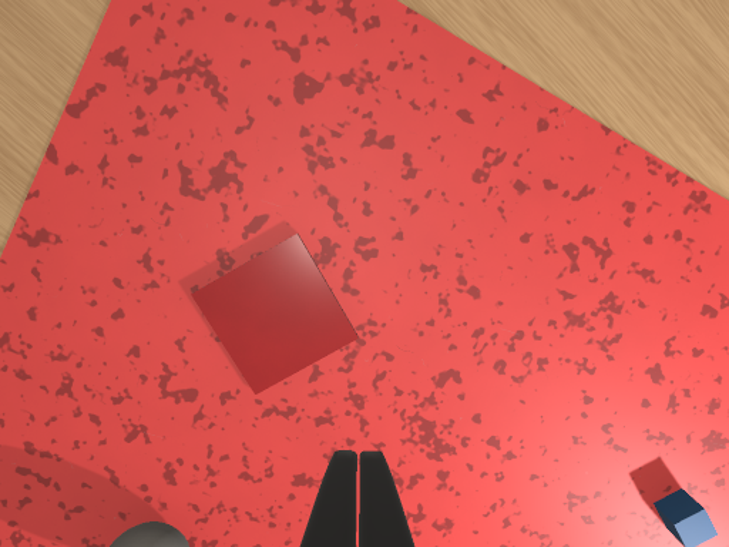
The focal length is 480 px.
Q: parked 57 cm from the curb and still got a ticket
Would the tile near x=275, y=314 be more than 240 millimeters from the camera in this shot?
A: Yes
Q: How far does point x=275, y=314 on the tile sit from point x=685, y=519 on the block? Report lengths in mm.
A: Close to 281 millimeters.
